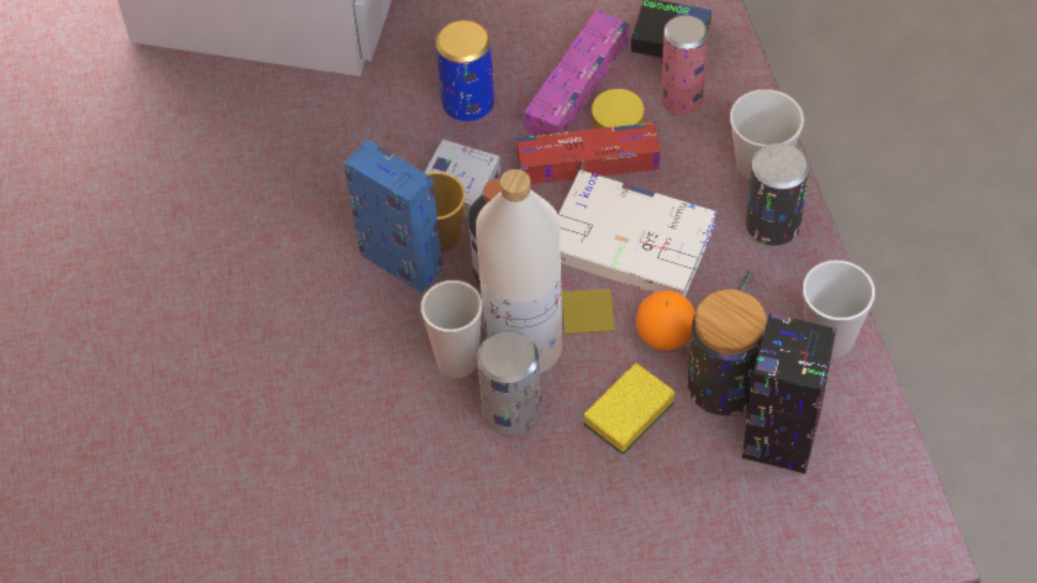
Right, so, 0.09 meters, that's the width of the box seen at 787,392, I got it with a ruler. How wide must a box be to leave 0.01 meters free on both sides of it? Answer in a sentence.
It works out to 0.11 meters.
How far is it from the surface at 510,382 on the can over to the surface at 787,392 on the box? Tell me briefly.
0.36 meters
